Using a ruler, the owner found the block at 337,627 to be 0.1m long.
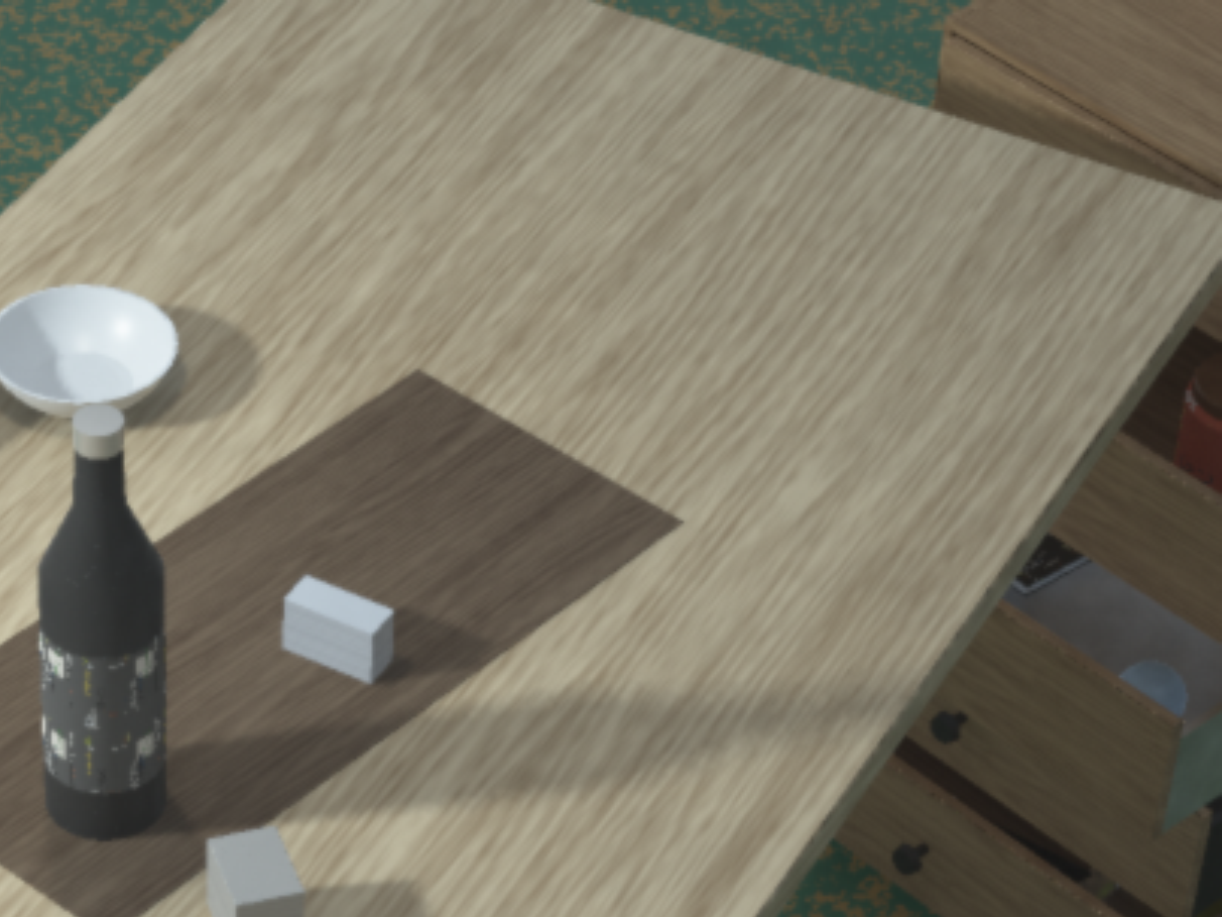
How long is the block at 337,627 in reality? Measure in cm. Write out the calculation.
Real size ≈ 10.0 cm, as given
Answer: 10.0 cm
